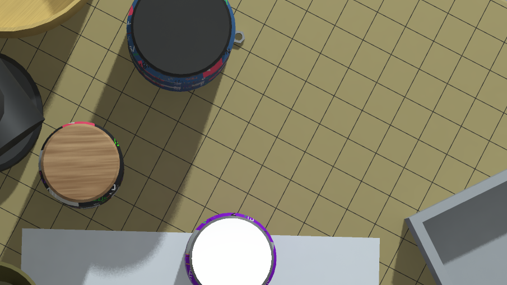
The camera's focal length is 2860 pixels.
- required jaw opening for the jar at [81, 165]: 0.07 m
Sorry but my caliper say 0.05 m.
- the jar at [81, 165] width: 0.05 m
